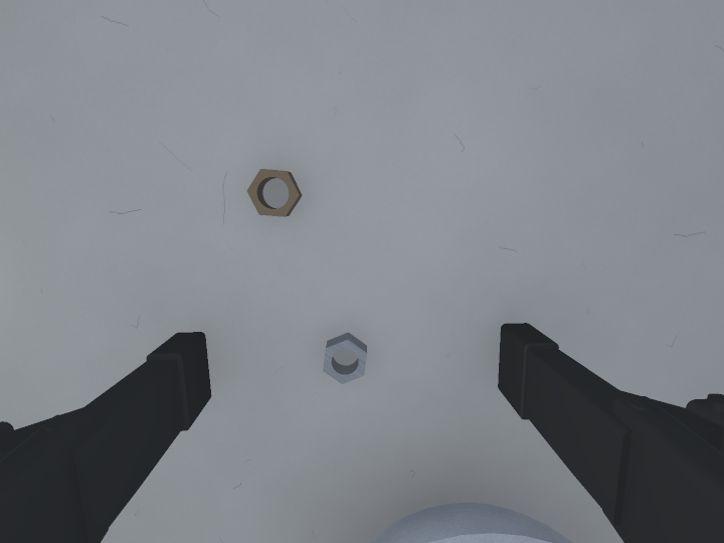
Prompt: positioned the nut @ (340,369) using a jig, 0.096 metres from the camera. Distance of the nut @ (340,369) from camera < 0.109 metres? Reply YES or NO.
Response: YES

